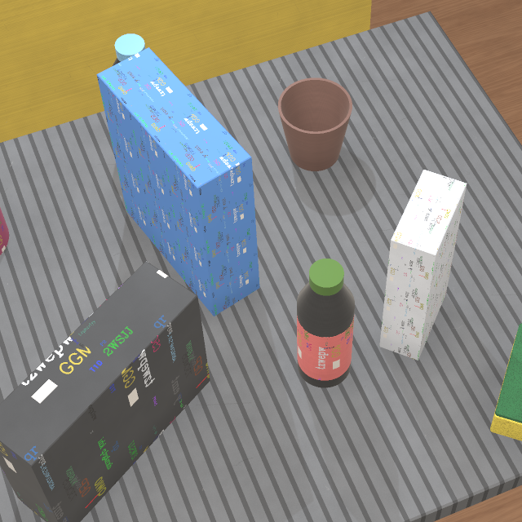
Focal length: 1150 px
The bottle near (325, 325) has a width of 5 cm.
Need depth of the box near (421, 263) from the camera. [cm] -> around 98 cm
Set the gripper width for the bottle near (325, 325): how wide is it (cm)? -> 5 cm
